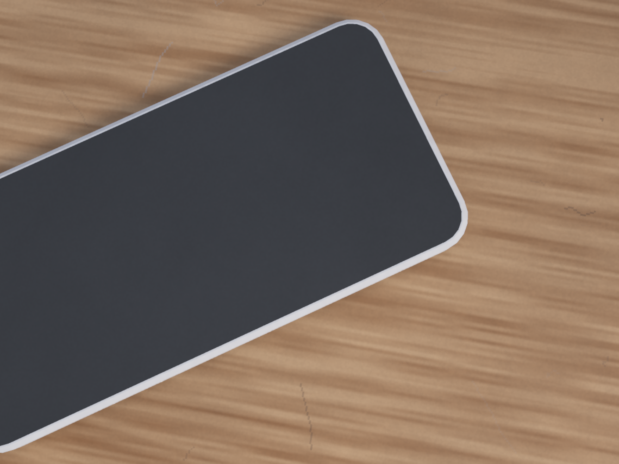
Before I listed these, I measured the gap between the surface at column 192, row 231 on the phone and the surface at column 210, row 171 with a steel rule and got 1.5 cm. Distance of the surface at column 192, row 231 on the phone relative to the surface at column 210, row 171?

1.5 cm.

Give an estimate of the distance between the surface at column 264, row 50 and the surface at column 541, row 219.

Around 8 cm.

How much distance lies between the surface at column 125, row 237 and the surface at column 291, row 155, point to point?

Around 4.4 cm.

